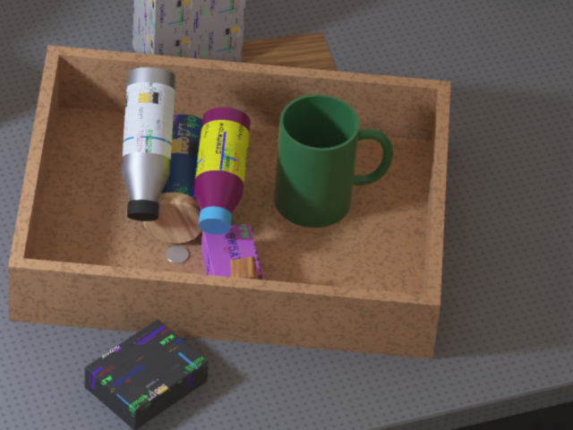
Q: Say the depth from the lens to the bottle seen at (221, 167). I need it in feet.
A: 9.6 feet.
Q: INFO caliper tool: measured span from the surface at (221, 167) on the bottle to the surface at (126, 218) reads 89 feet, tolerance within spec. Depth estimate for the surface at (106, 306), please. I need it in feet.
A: It's 9.5 feet away.
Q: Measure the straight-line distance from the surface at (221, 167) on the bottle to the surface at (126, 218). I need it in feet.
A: That 89 feet doesn't fit this picture. I'd estimate 0.4 feet.
